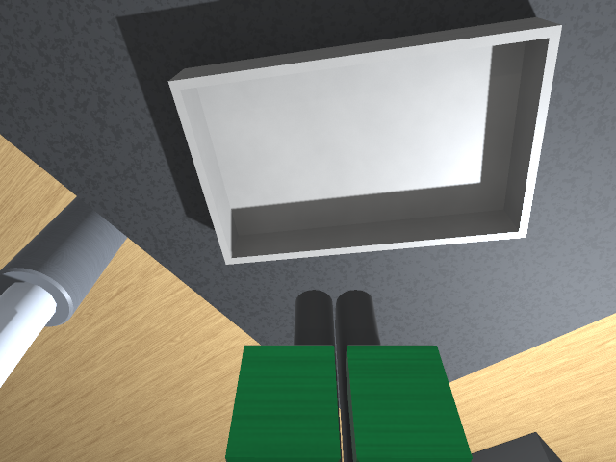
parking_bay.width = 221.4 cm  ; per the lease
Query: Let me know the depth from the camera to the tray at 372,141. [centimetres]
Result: 37.3 cm from the camera.
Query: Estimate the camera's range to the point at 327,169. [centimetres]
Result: That's 39 cm.
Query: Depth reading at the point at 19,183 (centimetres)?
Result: Close to 118 cm.
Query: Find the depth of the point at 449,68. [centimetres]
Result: Maybe 33.7 cm.
